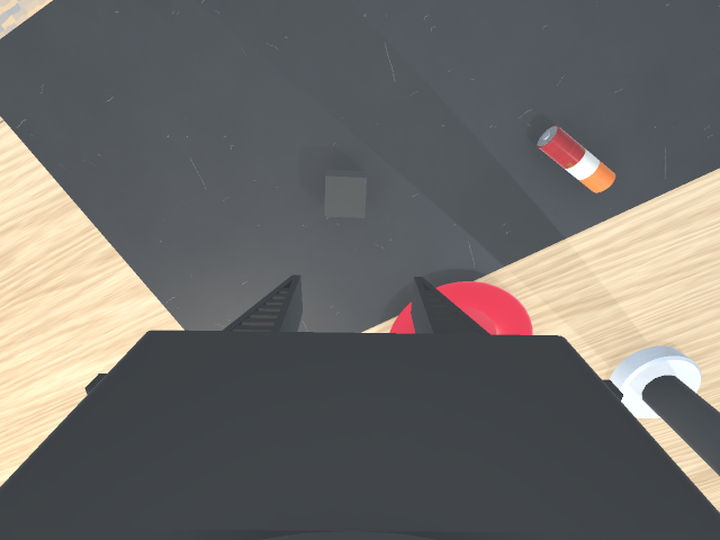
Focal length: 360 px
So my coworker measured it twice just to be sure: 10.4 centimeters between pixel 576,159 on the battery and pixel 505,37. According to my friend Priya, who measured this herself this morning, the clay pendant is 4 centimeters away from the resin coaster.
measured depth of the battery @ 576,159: 27.9 centimeters
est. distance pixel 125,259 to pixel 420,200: 26.3 centimeters
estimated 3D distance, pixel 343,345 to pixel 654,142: 35.3 centimeters
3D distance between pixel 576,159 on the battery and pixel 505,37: 10.4 centimeters
